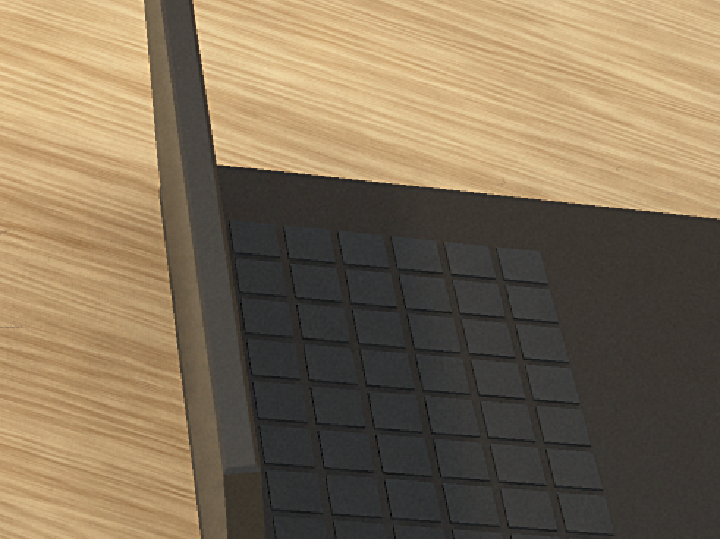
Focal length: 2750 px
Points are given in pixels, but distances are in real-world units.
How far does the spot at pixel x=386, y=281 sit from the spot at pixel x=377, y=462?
8.4 cm
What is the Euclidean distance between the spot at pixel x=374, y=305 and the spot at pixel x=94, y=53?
15.7 cm
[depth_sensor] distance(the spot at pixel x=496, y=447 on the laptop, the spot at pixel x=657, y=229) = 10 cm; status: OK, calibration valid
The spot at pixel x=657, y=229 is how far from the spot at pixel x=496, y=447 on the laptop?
10 cm
